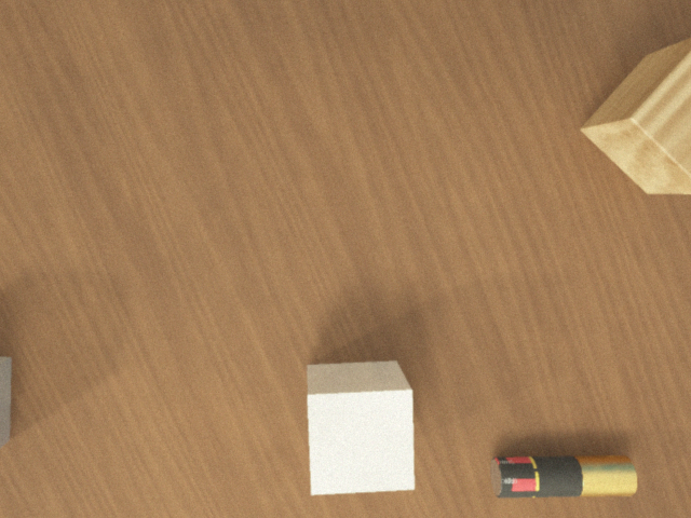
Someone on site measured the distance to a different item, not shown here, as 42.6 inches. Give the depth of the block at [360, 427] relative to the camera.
7.6 inches
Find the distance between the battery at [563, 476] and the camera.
8.7 inches
